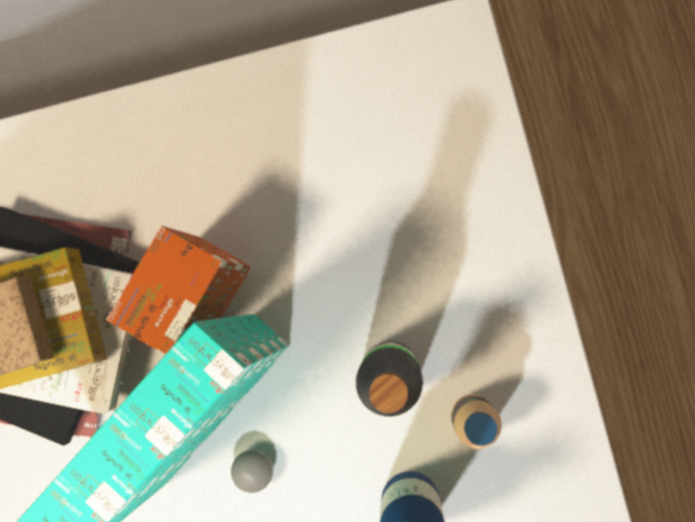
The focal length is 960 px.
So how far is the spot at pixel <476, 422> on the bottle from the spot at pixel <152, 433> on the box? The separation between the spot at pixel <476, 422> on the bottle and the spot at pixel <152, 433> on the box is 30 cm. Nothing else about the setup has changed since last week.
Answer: 30 cm
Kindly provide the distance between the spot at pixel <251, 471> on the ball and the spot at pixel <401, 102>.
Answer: I get 37.9 cm.
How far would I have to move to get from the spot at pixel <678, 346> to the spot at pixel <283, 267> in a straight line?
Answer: Straight line: 101.4 cm.
